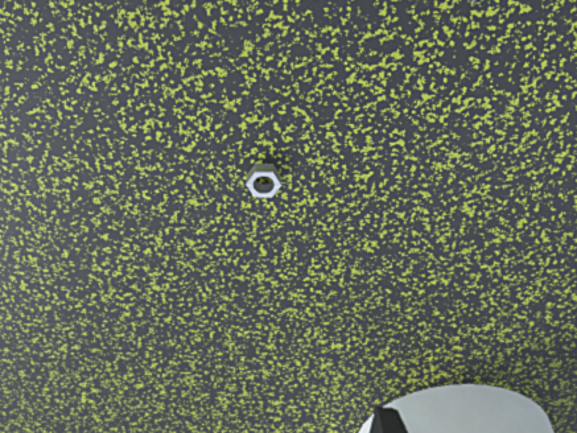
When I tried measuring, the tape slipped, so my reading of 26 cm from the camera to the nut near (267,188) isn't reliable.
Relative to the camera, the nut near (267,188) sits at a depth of 20.5 cm.
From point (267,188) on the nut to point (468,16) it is 7.7 cm.
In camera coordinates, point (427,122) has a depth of 19.5 cm.
